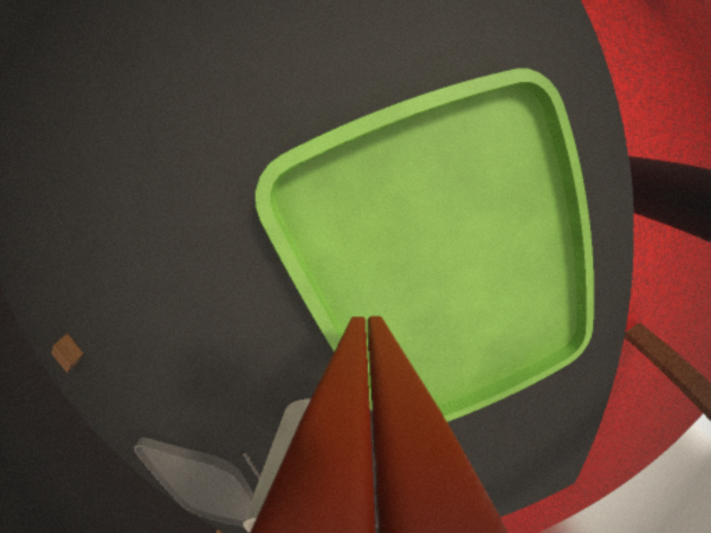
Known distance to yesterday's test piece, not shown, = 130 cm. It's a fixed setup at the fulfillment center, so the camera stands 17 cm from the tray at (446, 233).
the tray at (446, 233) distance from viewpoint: 17 cm.
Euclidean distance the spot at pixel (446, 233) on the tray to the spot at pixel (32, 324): 47 cm.
